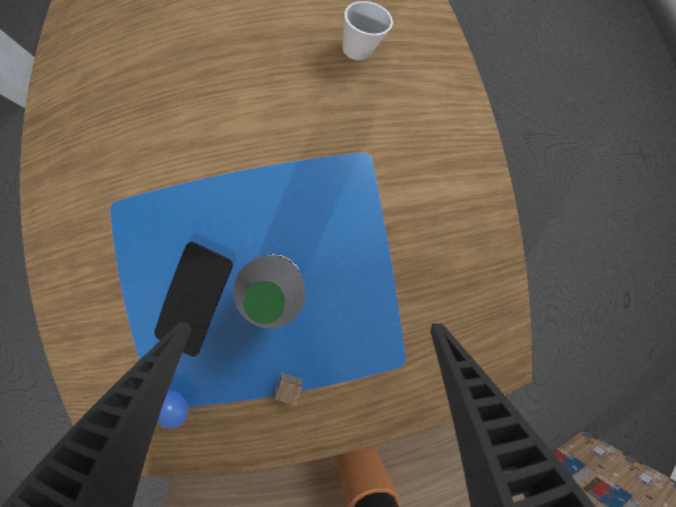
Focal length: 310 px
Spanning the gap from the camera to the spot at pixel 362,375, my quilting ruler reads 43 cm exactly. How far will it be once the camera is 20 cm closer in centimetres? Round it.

That comes to 23 cm.

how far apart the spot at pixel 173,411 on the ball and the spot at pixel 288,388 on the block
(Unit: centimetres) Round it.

Straight line: 16 cm.

